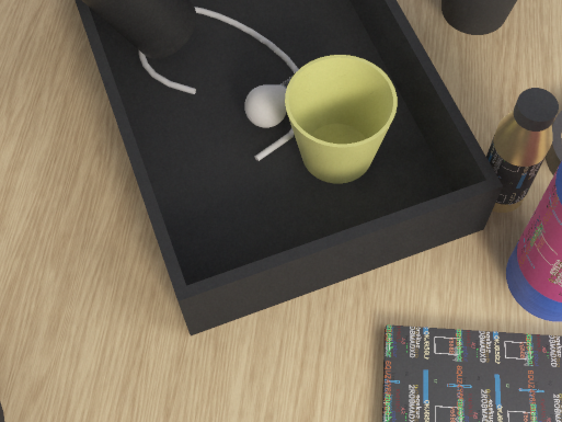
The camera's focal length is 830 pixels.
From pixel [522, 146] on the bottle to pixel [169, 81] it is 0.327 metres.
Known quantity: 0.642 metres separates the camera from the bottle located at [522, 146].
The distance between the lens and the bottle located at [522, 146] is 0.642 metres.
